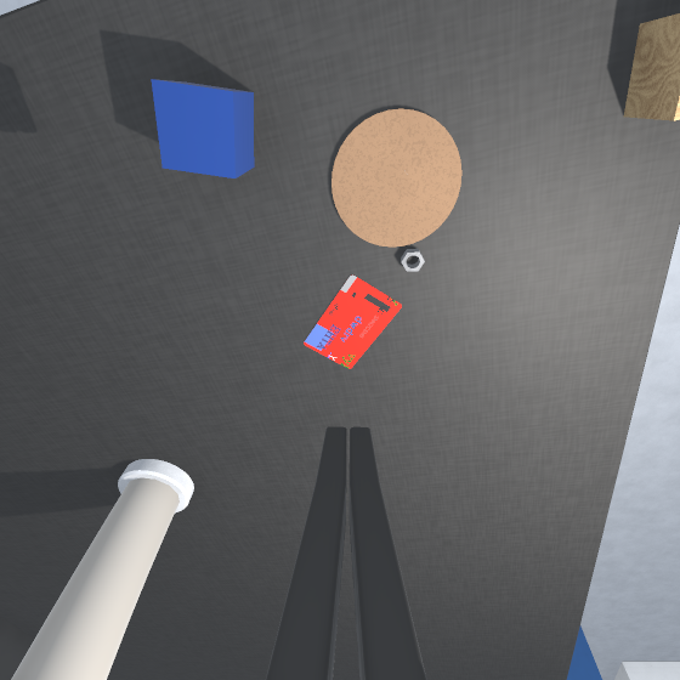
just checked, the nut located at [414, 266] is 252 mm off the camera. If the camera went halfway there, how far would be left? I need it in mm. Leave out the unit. 126
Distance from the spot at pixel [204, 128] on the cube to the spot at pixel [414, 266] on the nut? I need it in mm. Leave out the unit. 146
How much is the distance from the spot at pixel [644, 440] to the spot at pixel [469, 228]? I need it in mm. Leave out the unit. 1135
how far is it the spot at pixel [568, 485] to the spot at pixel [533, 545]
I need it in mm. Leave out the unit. 112
